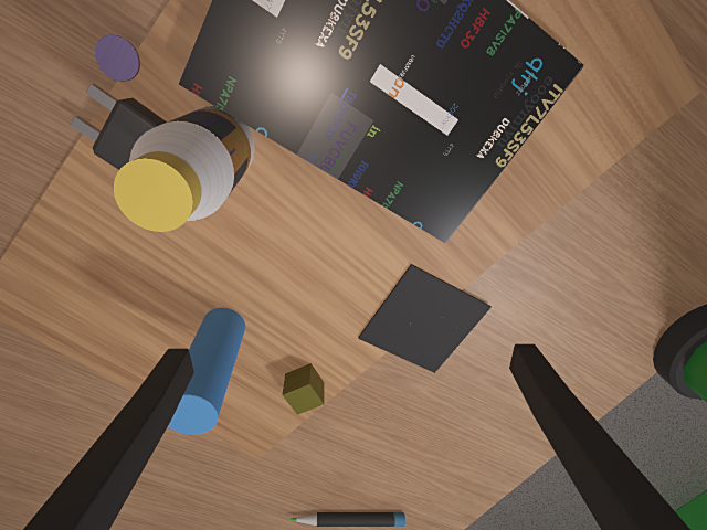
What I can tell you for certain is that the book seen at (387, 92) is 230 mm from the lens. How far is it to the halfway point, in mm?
115
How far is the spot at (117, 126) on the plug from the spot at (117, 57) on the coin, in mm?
38
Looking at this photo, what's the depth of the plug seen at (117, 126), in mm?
231
